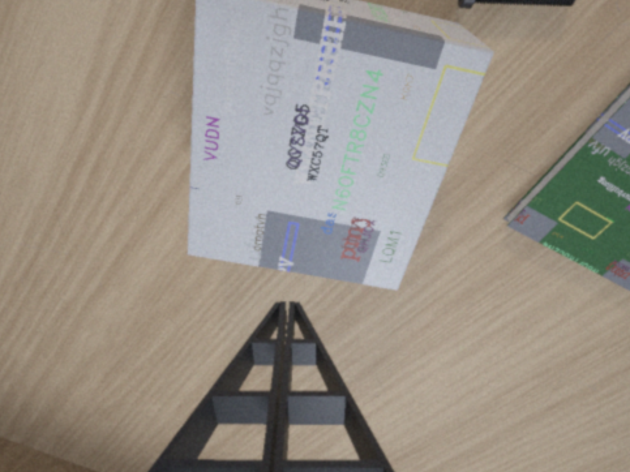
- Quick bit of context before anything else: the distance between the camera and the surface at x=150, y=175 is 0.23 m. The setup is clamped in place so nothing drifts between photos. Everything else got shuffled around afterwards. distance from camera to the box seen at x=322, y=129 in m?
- Approximately 0.159 m.
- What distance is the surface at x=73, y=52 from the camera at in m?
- Approximately 0.196 m.
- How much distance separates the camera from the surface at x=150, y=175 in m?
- 0.23 m.
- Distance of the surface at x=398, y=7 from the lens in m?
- Approximately 0.182 m.
